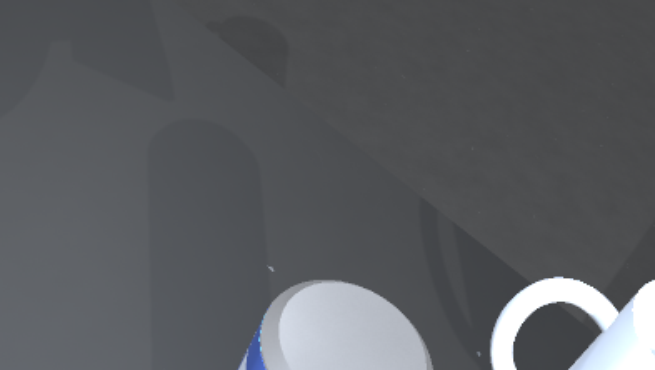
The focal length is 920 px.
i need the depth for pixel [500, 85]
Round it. Approximately 2.13 metres.
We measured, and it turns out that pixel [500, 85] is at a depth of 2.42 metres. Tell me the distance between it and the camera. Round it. 2.42 metres.
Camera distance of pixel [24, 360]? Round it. Approximately 0.43 metres.
